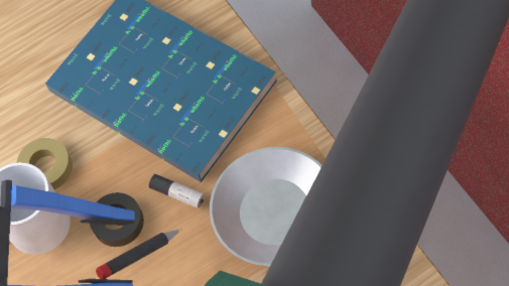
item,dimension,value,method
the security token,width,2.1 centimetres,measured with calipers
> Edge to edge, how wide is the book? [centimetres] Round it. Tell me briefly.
Approximately 16 centimetres.
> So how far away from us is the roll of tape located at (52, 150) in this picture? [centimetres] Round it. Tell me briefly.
Depth: 132 centimetres.
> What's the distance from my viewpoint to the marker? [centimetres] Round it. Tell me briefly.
About 101 centimetres.
